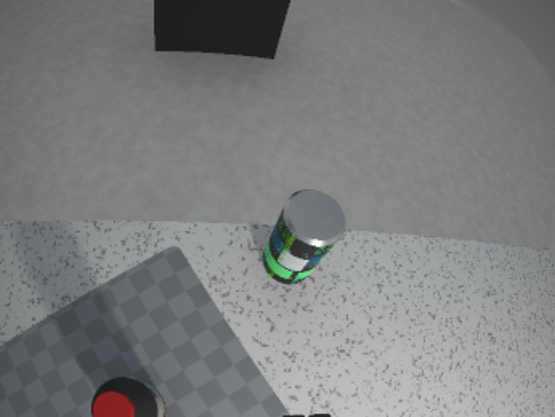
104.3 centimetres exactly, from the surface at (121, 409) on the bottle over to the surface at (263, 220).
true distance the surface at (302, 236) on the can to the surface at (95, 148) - 121.2 centimetres
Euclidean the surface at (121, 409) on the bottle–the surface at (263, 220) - 104.3 centimetres
